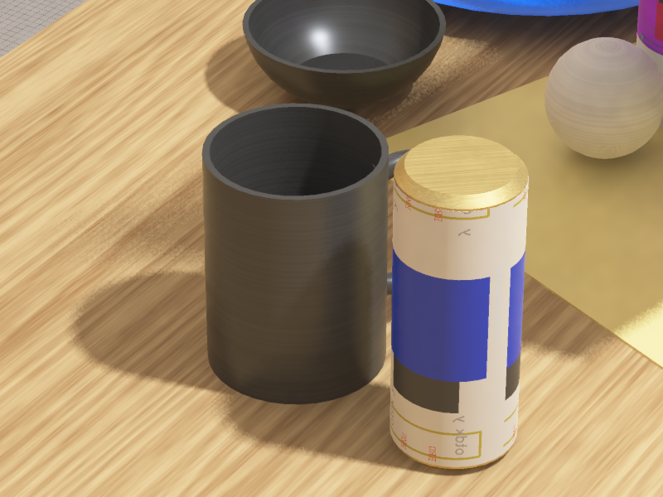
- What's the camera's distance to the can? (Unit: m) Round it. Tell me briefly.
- 1.14 metres.
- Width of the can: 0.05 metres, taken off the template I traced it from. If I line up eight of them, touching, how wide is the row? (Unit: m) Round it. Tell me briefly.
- That comes to 0.4 metres.
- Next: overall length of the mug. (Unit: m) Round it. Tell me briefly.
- 0.12 metres.
